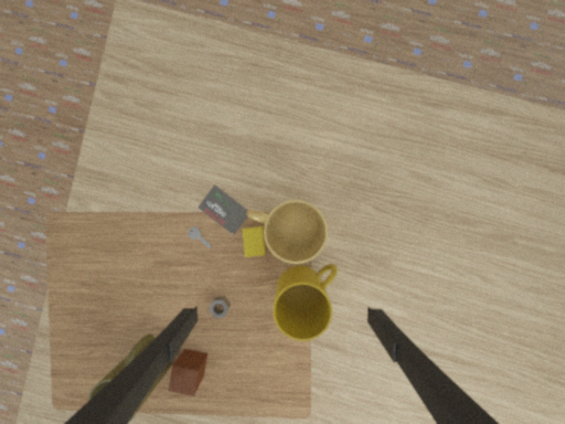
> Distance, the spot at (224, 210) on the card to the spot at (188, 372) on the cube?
Roughly 28.5cm
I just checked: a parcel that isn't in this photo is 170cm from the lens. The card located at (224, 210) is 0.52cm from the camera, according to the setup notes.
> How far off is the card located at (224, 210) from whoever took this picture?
0.52cm can't be right. It looks like about 41.2cm.
